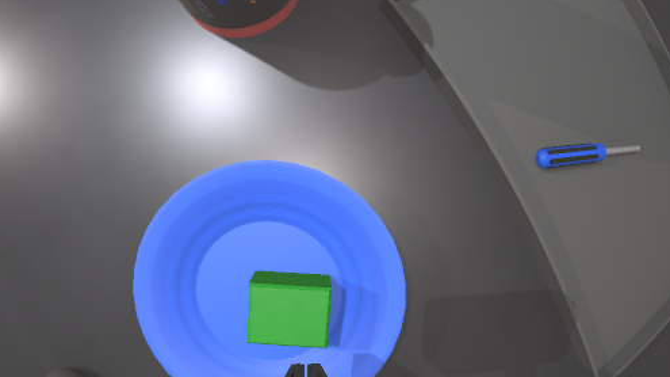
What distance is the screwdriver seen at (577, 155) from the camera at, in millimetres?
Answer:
203
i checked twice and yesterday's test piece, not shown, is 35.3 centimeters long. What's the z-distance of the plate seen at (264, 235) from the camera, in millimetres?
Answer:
205
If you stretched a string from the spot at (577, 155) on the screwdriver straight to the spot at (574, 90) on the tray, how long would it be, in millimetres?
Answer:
43
